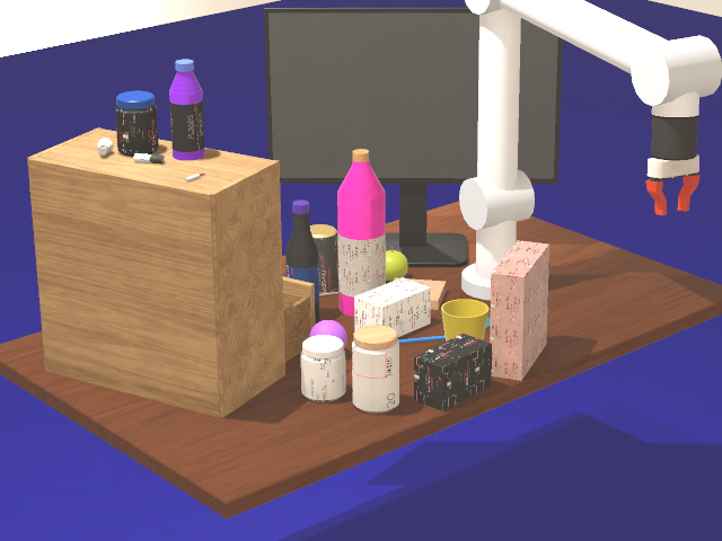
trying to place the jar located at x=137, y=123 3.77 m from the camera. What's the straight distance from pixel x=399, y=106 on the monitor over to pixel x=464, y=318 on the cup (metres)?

Estimated: 0.59 m.

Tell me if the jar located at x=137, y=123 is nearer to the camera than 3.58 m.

yes

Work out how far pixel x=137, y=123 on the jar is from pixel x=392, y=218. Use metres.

Roughly 2.89 m in a straight line.

